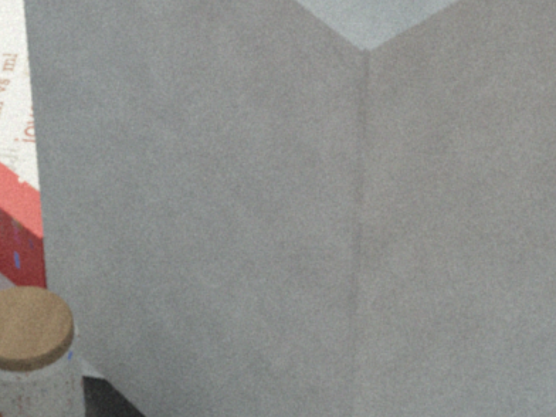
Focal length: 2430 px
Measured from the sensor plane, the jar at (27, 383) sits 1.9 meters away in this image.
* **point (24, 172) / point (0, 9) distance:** 0.24 meters.
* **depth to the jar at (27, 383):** 1.9 meters.
